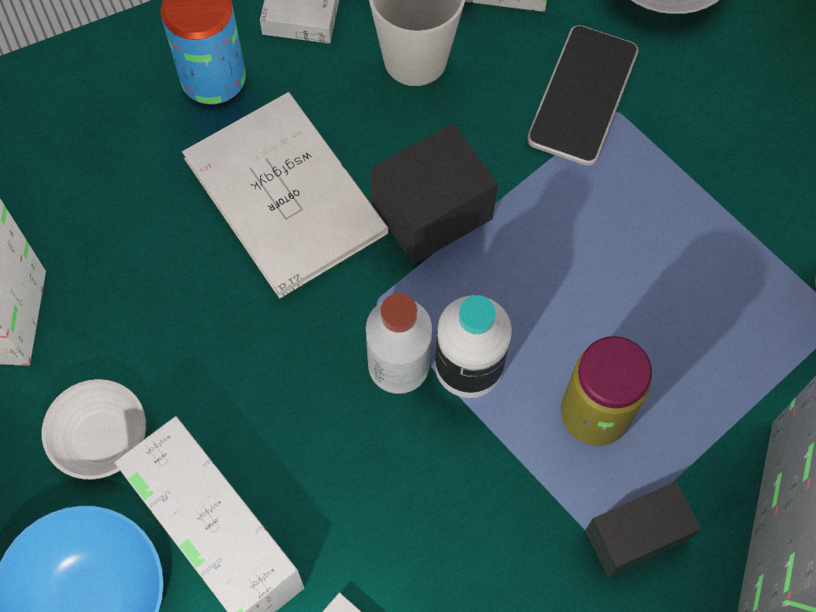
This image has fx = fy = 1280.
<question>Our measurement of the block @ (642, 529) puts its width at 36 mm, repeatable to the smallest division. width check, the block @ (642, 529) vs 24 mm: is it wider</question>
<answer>Yes.</answer>
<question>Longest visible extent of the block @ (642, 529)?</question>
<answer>~65 mm.</answer>
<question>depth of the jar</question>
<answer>~772 mm.</answer>
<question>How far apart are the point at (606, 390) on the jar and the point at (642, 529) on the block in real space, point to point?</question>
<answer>~94 mm.</answer>
